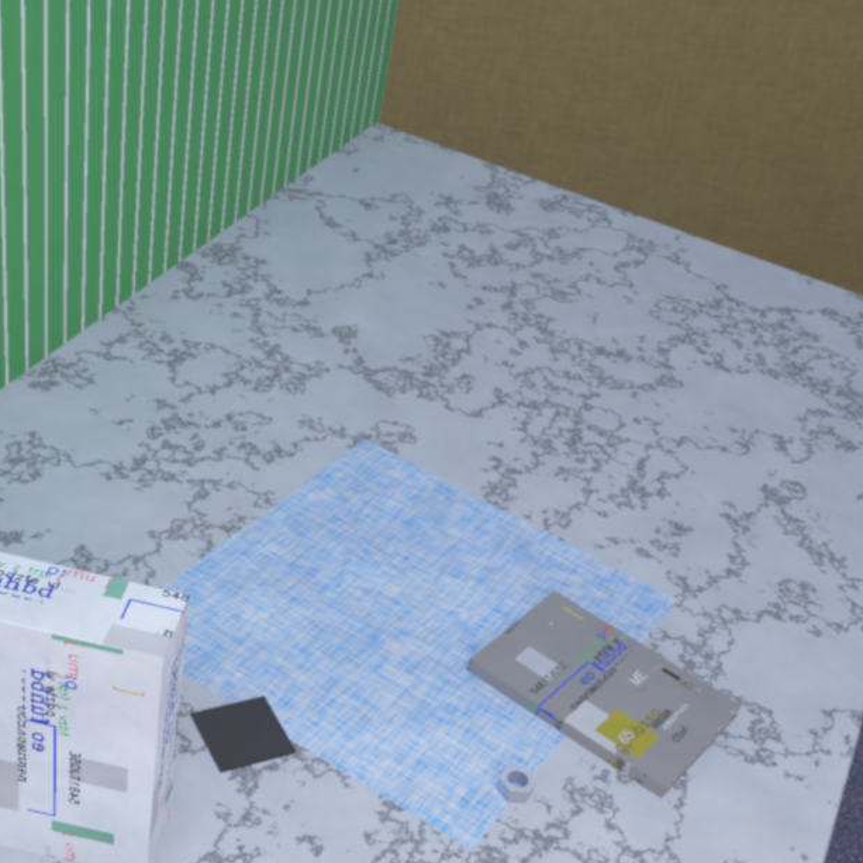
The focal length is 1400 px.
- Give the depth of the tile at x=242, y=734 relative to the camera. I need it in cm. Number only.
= 107.8
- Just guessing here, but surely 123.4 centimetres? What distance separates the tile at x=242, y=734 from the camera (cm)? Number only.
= 107.8
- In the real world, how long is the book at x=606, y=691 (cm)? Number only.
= 19.5
